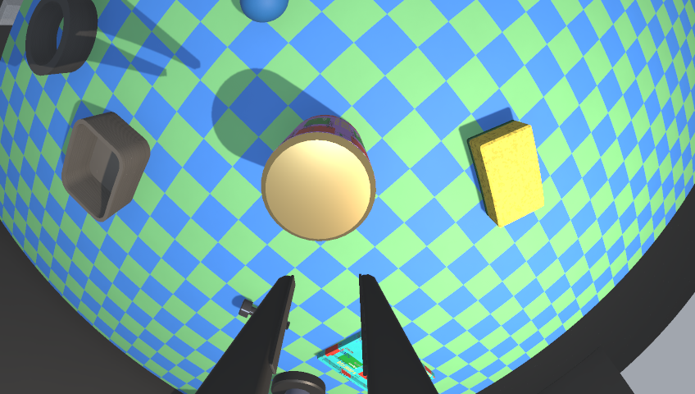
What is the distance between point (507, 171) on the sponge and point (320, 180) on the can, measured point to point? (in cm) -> roughly 19 centimetres
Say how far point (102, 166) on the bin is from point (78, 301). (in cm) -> roughly 31.5 centimetres
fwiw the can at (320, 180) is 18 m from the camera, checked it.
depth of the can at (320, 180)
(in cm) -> It looks closer to 18.2 centimetres, so I'd double-check that 18 m.
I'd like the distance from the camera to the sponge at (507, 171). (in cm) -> roughly 26.1 centimetres
